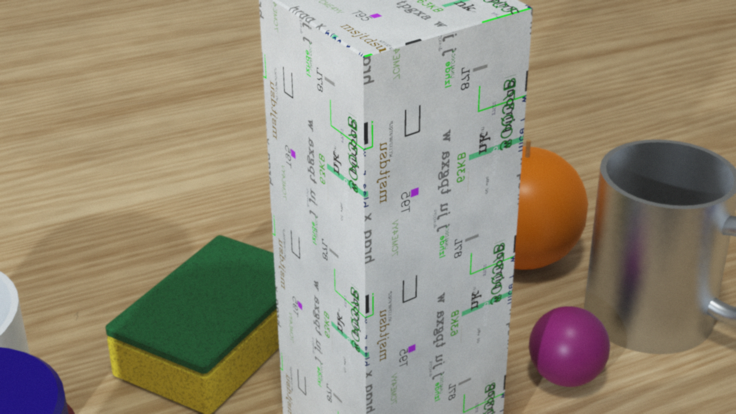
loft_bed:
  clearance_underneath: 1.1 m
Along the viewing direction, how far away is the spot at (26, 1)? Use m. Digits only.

1.021

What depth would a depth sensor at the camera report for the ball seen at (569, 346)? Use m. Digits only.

0.569

